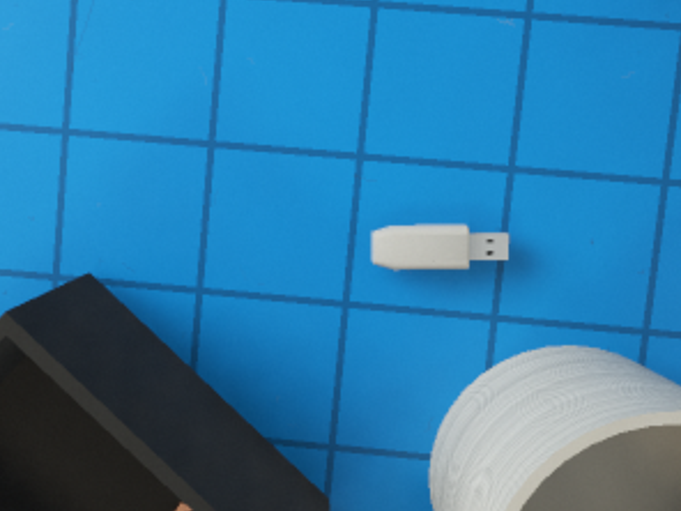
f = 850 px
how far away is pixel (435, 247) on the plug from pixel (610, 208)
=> 5.7 cm
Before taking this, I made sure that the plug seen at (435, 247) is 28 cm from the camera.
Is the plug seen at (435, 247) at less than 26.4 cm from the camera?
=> No
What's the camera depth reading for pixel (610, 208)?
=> 29.4 cm
